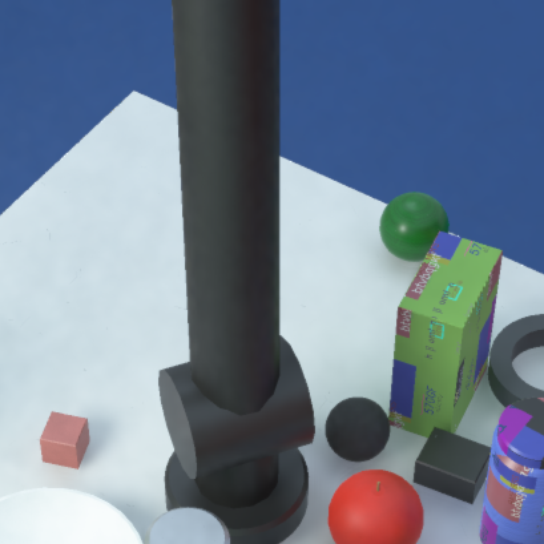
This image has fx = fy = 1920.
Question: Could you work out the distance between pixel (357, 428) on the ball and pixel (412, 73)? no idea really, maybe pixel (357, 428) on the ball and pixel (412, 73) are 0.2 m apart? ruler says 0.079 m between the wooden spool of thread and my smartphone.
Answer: About 1.6 m.

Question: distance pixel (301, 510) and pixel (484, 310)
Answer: About 0.2 m.

